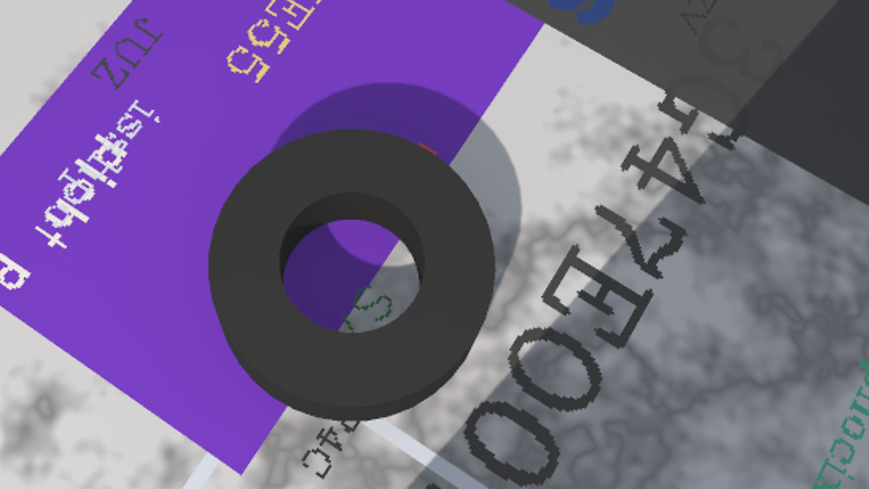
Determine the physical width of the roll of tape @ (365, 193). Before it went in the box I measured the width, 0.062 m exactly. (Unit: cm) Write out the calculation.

Actual span = 6.2 cm (as stated)
No estimate is needed, so the answer is 6.2 cm.
